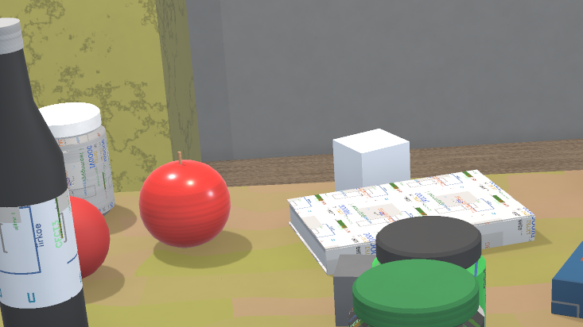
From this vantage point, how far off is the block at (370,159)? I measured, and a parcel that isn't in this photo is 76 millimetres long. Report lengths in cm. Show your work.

True span ≈ 6.7 cm
Edges: (334, 163), (408, 152)
Apparent span = √((408 - 334)² + (163 - 152)²) = 75 px
Focal length ≈ 1250 px
Distance = focal length × true span / apparent span = 1250 × 6.7 / 75 = 111.7 cm
